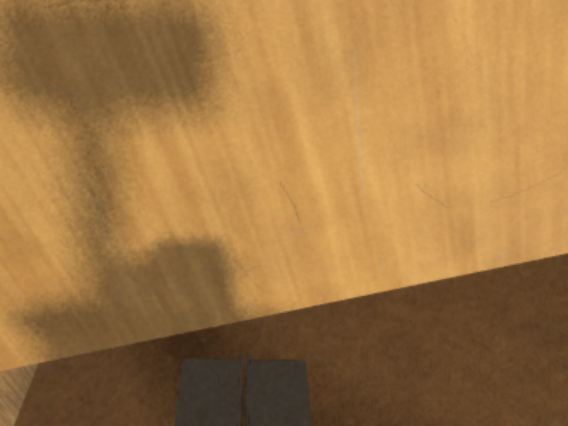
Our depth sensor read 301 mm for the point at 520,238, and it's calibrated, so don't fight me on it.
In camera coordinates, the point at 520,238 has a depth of 301 mm.
